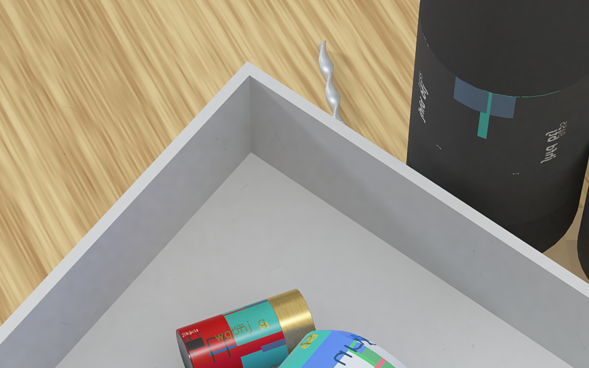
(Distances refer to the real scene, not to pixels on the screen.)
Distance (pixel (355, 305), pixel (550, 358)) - 97 mm.
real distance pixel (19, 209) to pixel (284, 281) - 138 mm.
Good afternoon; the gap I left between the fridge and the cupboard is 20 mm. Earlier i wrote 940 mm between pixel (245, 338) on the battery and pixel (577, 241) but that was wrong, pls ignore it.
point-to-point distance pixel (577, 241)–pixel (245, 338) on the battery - 180 mm.
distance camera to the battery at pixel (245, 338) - 1173 mm.
